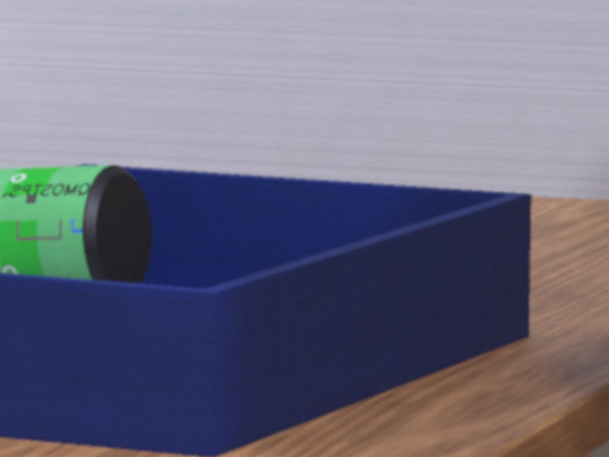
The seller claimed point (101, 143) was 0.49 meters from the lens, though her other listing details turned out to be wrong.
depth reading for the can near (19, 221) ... 2.26 meters
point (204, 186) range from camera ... 2.52 meters
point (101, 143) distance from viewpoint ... 3.1 meters
